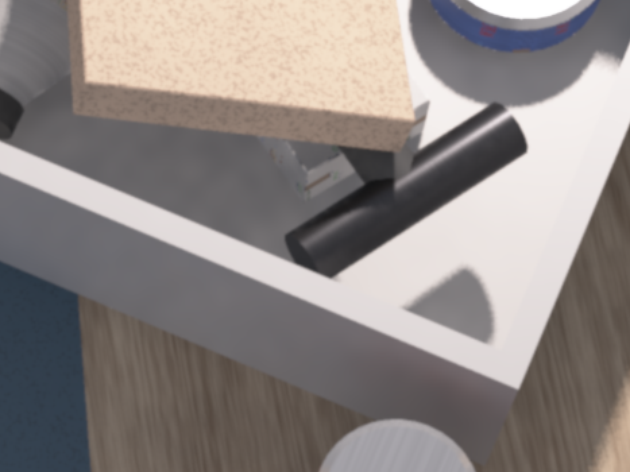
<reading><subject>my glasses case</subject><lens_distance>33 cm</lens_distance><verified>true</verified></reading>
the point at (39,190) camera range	116 cm
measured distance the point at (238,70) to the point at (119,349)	16 cm
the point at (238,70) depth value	117 cm
